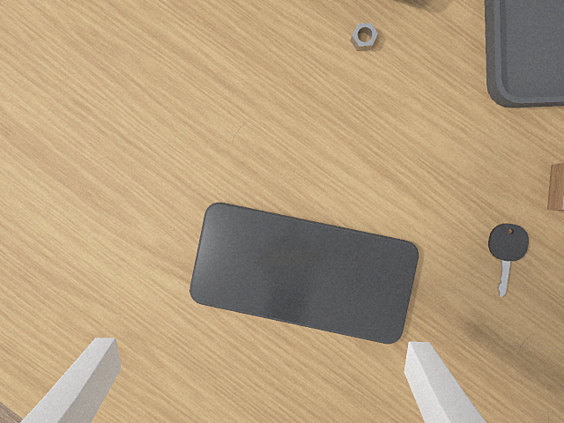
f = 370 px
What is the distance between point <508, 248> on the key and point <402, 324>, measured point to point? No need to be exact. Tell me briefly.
approx 9 cm
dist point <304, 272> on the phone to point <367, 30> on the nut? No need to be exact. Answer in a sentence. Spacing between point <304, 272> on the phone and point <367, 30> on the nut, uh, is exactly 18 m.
Roughly 18 cm. The 18 m figure must have the wrong number or unit.
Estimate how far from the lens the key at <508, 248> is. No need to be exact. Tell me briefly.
Roughly 27 cm from the viewpoint.
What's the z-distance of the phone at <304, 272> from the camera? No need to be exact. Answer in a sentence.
It's about 27 cm away.
